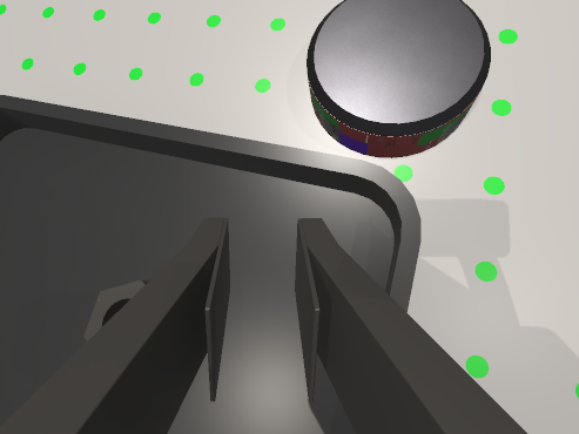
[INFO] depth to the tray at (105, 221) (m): 0.225
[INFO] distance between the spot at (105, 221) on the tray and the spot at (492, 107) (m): 0.221
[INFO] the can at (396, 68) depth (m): 0.189
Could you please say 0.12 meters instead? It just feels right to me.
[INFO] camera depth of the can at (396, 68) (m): 0.189
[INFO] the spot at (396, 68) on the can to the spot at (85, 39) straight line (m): 0.212
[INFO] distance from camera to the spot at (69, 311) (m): 0.214
